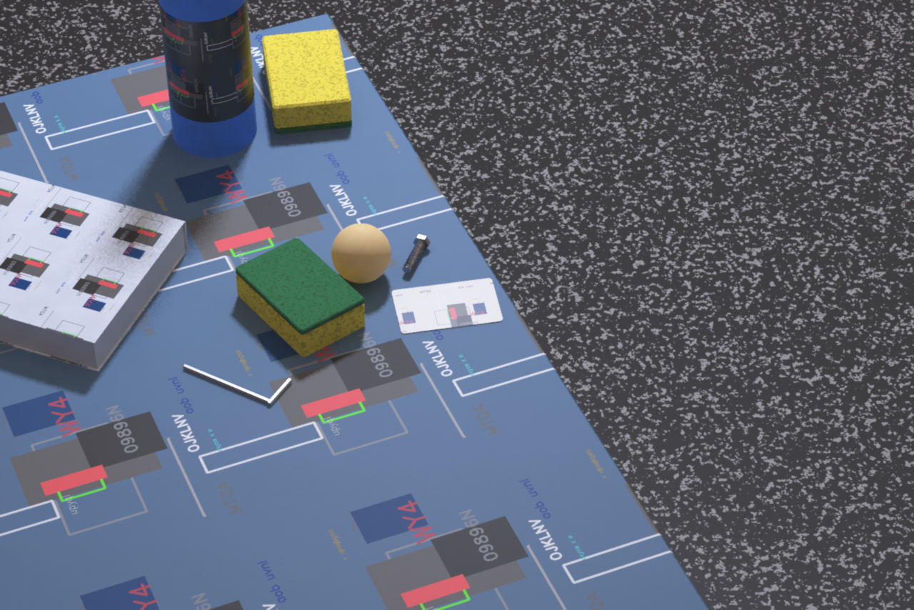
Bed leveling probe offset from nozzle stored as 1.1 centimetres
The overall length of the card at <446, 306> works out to 9 centimetres.
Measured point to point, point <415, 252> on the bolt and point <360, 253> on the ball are 7 centimetres apart.
